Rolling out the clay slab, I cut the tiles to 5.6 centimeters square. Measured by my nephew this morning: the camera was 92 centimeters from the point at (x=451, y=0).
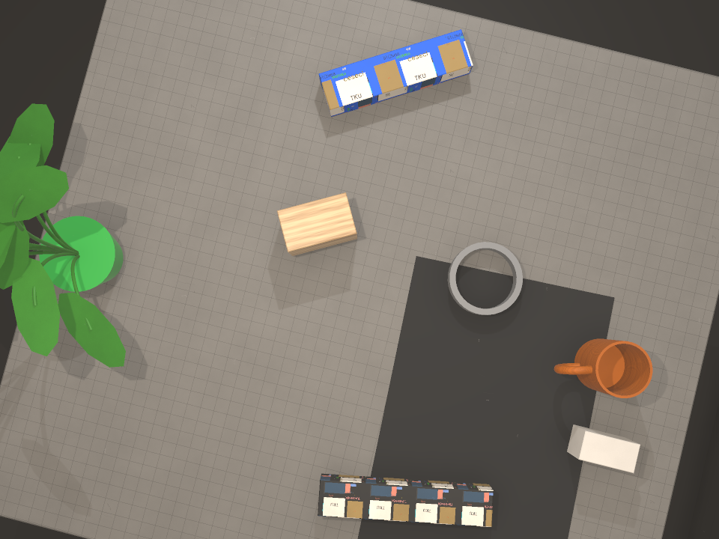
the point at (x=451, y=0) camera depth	92 centimeters
